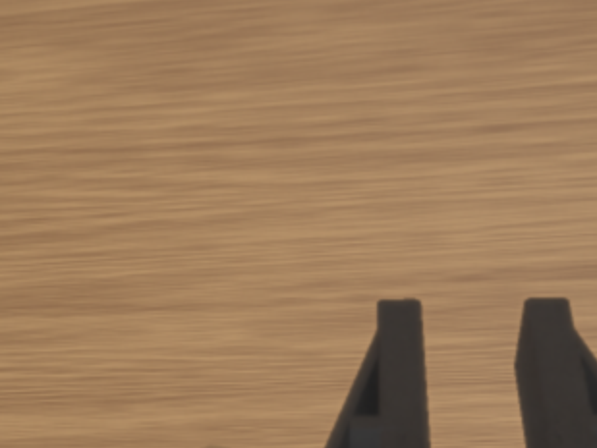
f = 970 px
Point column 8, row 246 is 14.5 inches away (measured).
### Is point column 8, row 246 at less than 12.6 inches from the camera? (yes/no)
No

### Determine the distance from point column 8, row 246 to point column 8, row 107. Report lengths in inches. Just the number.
2.9

